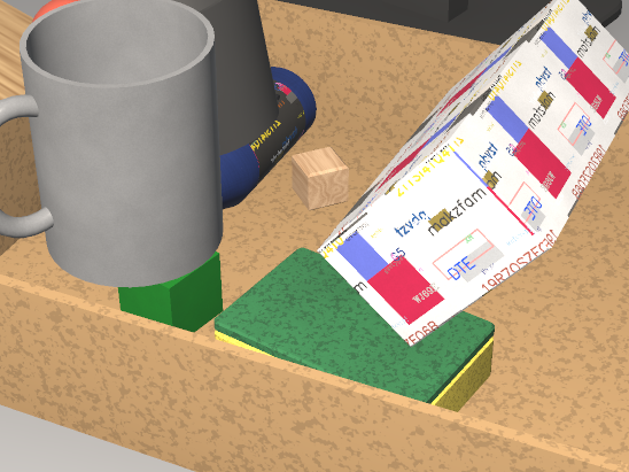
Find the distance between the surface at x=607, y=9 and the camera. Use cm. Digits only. 95.4
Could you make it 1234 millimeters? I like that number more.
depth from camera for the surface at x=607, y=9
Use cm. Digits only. 95.4
